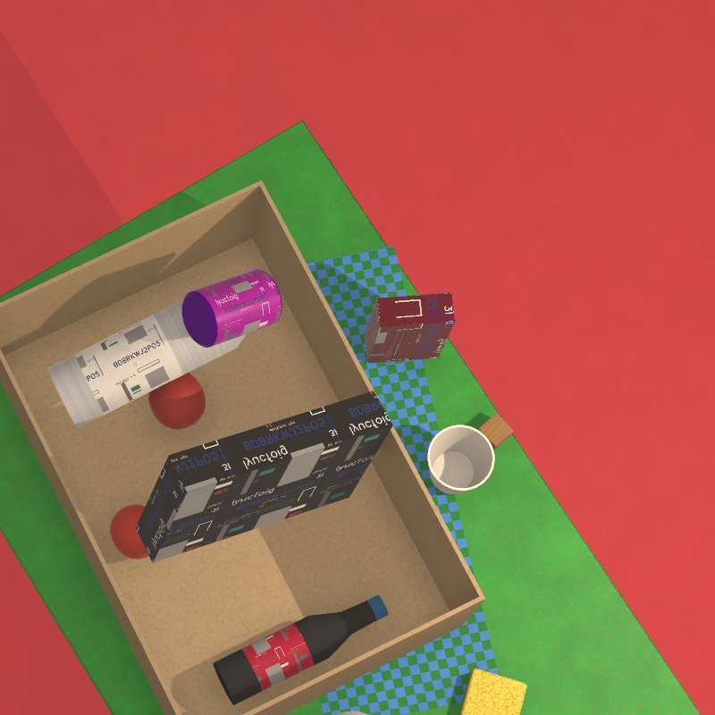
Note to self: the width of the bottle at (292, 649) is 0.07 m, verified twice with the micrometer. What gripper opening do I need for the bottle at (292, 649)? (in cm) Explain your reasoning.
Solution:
Real size ≈ 7.0 cm (your figure)
No estimate is needed, so the answer is 7.0 cm.
